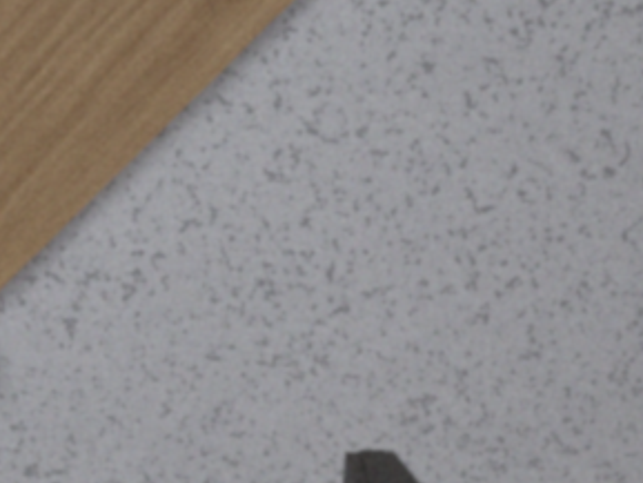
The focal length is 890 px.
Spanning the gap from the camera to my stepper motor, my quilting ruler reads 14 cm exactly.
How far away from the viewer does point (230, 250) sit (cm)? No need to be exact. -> 19
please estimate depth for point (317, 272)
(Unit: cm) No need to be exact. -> 19
